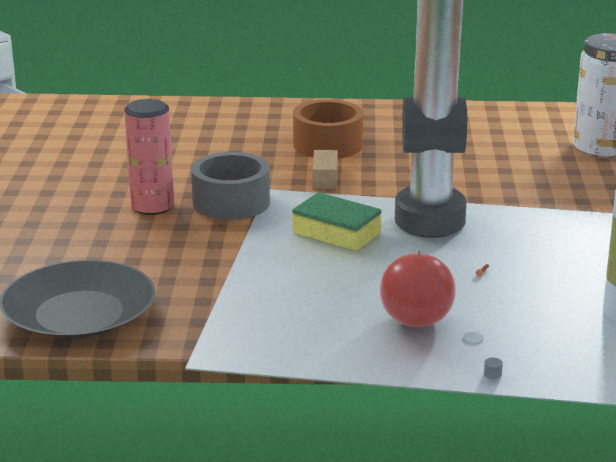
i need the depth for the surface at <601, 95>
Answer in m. The camera sees the surface at <601, 95> at a depth of 1.81 m.
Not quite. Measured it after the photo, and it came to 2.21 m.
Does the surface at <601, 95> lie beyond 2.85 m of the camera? Nope.
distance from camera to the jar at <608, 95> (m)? The z-distance from the camera to the jar at <608, 95> is 2.21 m.
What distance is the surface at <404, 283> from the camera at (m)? The range from the camera to the surface at <404, 283> is 1.73 m.
